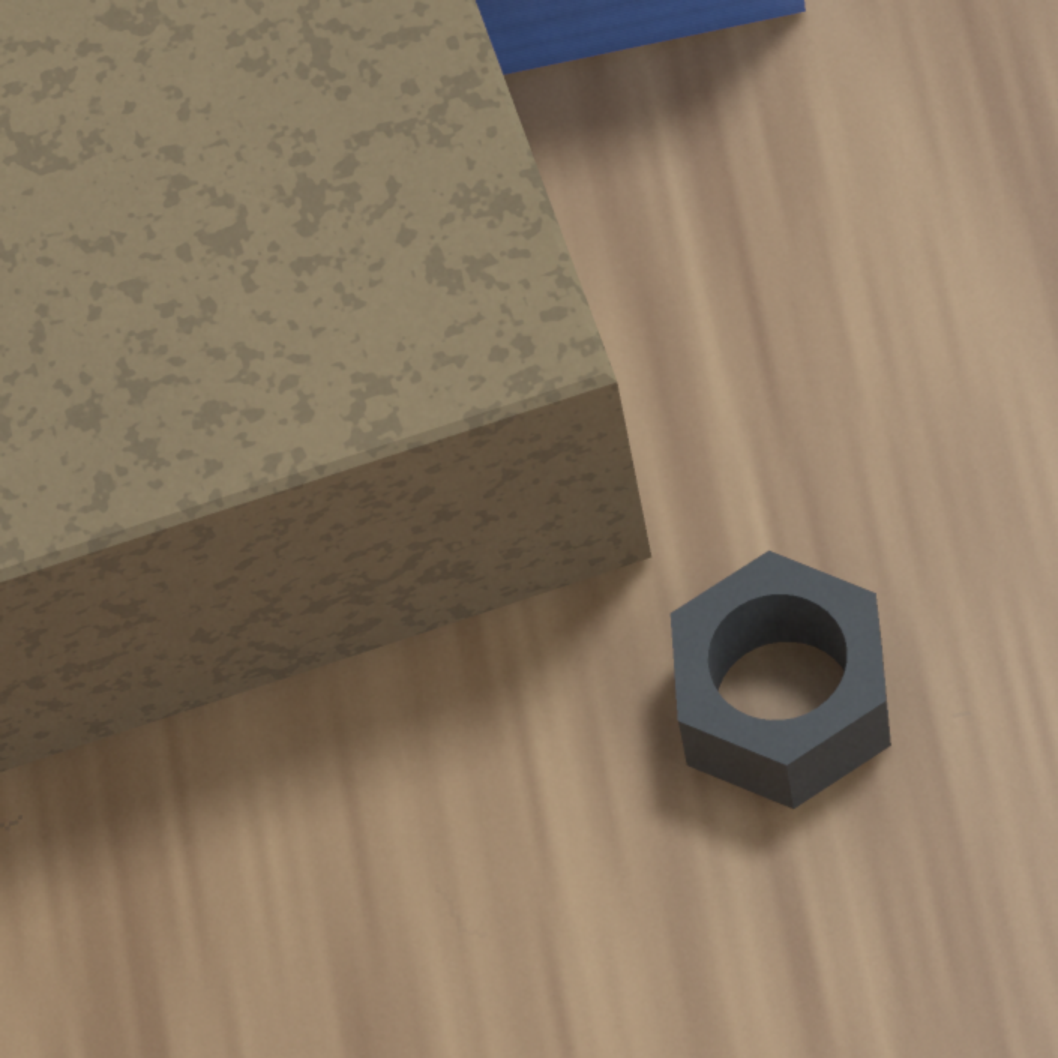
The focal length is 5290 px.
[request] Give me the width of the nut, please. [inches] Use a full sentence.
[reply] Measured across, the nut comes to 0.8 in.
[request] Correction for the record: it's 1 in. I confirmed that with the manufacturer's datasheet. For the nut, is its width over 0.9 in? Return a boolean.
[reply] True
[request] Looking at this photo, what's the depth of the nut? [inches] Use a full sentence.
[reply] Seen from the camera, the nut lies at a depth of 25.8 in.
